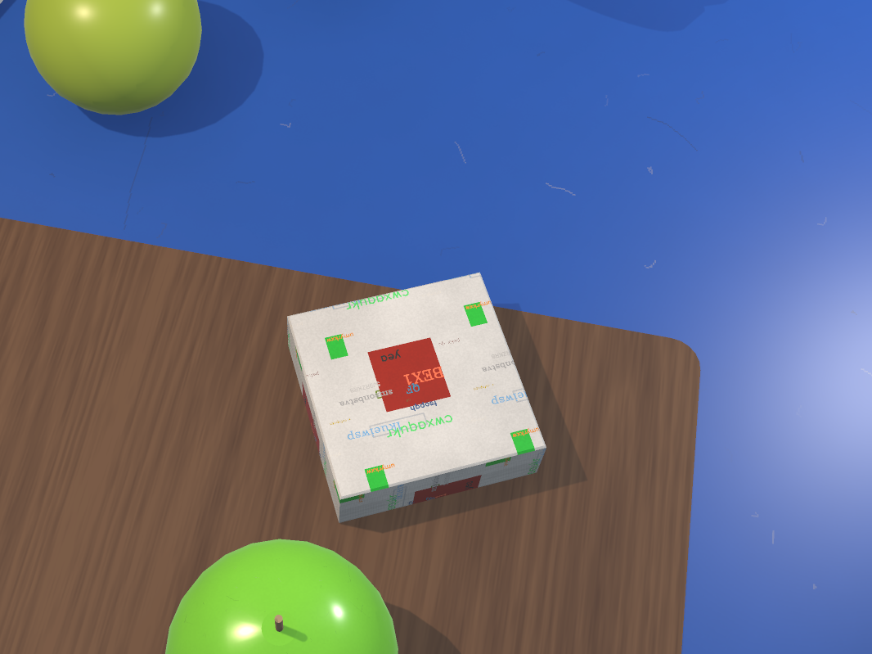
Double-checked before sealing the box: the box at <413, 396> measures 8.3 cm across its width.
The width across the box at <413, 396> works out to 8.3 cm.
